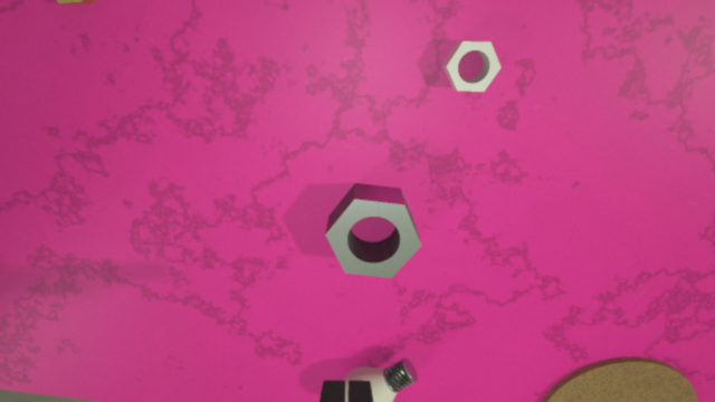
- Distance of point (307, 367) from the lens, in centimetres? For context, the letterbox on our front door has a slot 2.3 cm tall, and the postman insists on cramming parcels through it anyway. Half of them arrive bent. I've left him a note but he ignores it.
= 24.4
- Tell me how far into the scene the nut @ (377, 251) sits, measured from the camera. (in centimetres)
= 20
